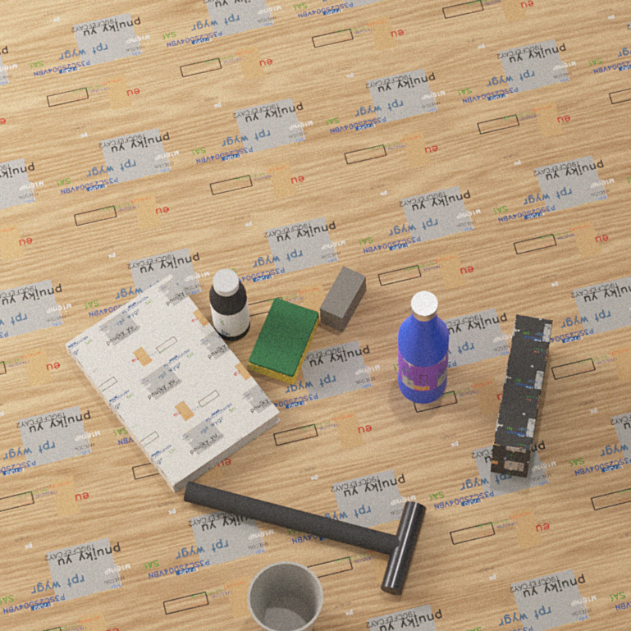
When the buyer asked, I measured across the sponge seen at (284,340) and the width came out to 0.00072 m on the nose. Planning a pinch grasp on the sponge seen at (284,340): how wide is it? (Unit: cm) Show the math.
0.00072 m can't be right, so I'll go by the picture.
Distance: about 309.4 cm
Edges: (261, 331), (307, 350)
Size in the image = sqrt((307 - 261)^2 + (350 - 331)^2) = 50 px
Focal length: about 2540 px
Real size = distance * size in the image / focal length = 309.4 * 50 / 2540 = 6.1 cm
